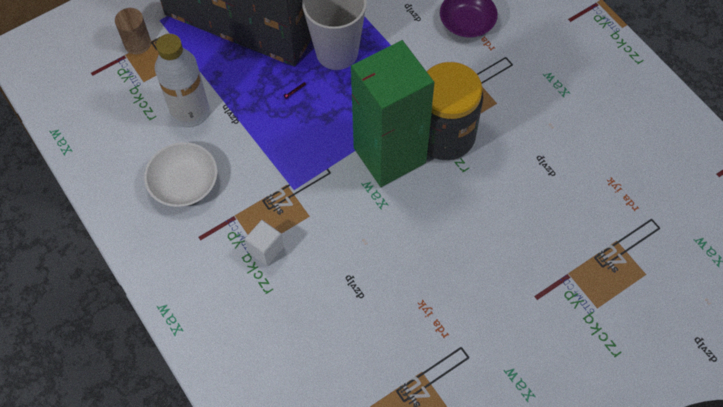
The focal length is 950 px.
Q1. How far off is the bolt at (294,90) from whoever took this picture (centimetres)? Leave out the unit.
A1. 127.7

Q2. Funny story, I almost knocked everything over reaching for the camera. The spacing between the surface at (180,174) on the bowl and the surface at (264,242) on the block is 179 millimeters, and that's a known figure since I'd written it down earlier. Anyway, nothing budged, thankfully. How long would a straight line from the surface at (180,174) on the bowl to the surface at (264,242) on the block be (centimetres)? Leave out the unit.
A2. 17.9

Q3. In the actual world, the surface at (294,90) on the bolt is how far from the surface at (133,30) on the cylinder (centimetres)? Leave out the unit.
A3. 24.3

